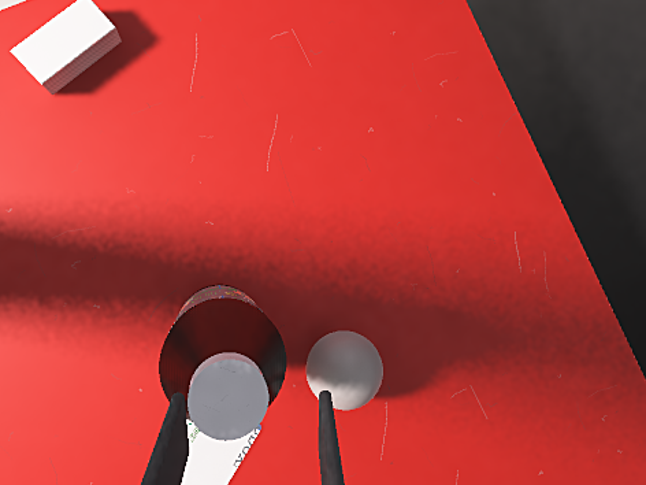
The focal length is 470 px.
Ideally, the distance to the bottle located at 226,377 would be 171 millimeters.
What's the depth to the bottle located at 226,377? About 173 millimeters.
